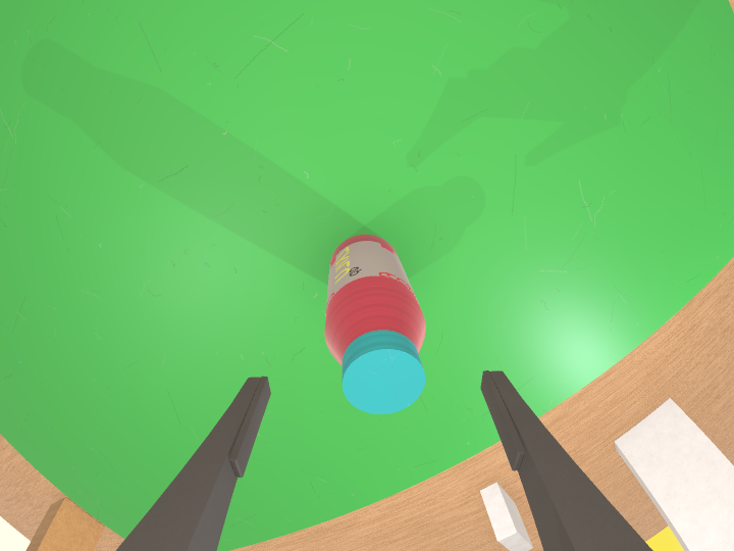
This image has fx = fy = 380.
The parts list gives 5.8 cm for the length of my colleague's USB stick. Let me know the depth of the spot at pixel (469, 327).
26.3 cm
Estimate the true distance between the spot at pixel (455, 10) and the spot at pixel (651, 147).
18 cm
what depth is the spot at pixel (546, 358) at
28 cm
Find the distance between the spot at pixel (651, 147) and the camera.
22 cm
